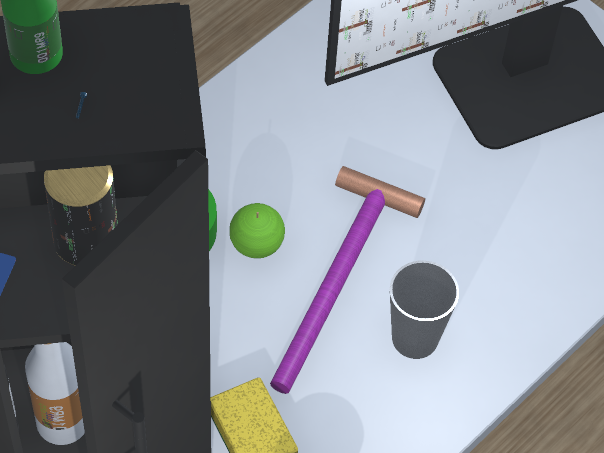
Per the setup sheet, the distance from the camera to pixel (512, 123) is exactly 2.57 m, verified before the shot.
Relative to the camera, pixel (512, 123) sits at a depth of 2.57 m.
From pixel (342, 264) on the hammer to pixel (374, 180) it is 0.14 m.
